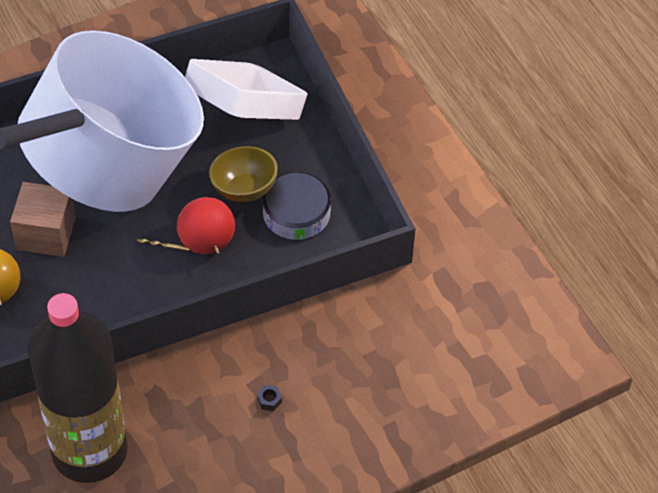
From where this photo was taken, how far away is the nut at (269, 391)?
approximately 7.2 feet
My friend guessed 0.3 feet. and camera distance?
approximately 7.2 feet
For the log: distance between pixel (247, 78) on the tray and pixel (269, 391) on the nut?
approximately 1.5 feet
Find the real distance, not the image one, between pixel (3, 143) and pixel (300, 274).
approximately 1.3 feet
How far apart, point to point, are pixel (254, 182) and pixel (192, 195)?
approximately 0.3 feet
